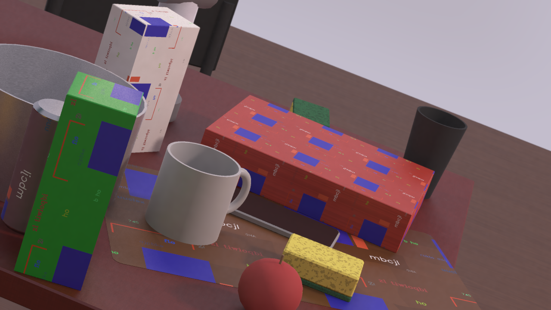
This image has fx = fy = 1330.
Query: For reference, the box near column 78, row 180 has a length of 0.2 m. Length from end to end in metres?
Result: 0.2 m
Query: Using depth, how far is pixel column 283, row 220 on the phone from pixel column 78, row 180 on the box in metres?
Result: ~0.41 m
